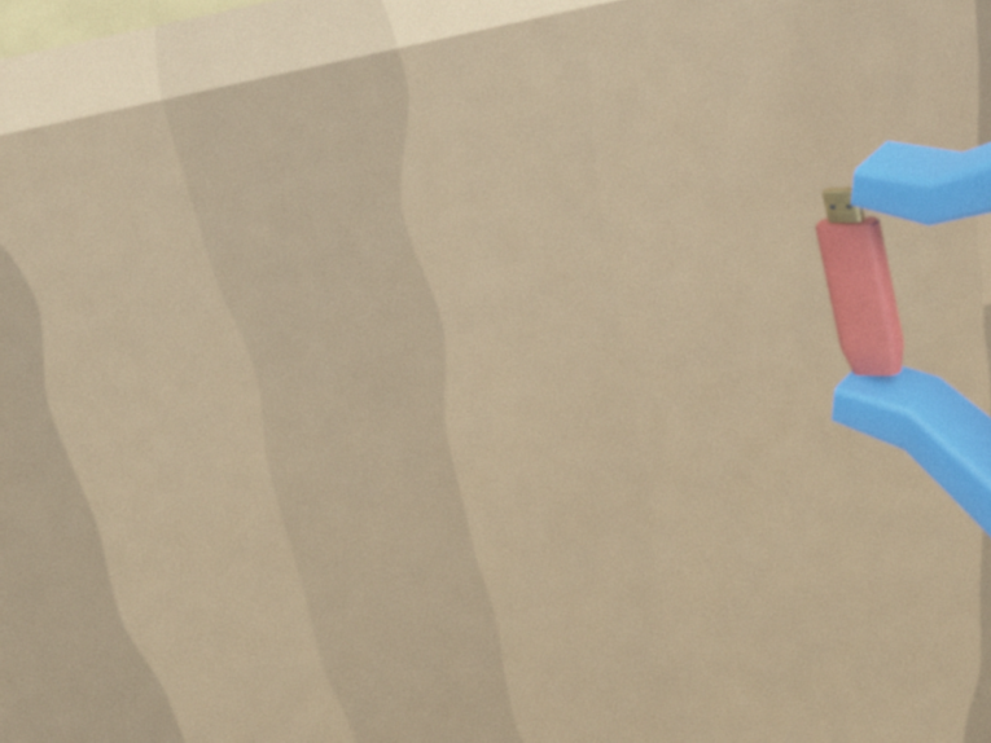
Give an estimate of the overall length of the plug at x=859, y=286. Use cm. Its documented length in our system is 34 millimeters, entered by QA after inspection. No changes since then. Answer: 3.4
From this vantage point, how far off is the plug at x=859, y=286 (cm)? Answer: 55.3
